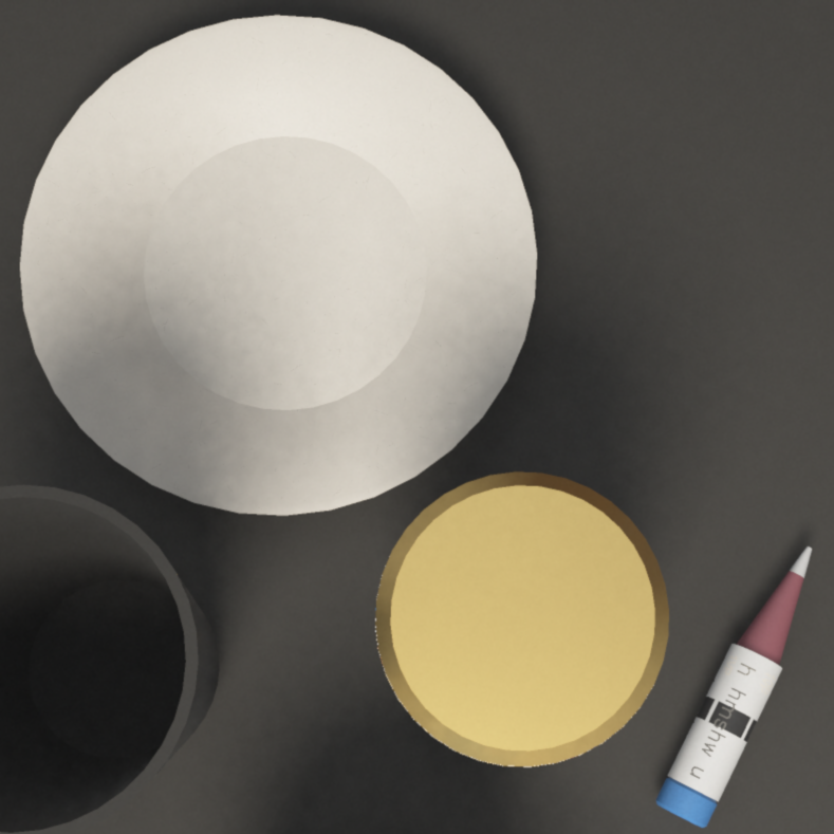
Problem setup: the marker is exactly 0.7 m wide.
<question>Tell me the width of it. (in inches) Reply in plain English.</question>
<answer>0.7 m can't be right. It looks like about 0.7 inches.</answer>
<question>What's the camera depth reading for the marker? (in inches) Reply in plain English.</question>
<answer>The marker sits about 19.5 inches away.</answer>
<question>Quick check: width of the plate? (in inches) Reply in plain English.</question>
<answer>6.3 inches, roughly.</answer>
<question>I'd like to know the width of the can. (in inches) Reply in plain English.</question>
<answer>Maybe 2.9 inches.</answer>
